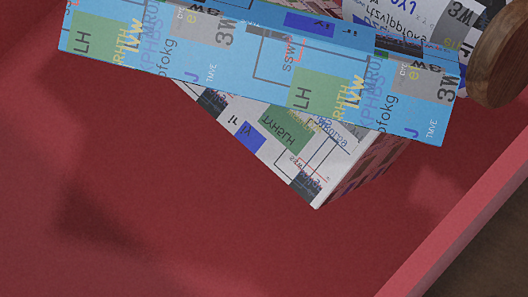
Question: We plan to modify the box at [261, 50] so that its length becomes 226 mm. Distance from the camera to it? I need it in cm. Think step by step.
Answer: Actual size ≈ 19.4 cm
Edge pixels: (68, 1), (454, 99)
Size in the image = √((454 − 68)² + (99 − 1)²) = 398 px
Focal length ≈ 1430 px
Depth = focal length × actual size / size in the image = 1430 × 19.4 / 398 = 69.7 cm
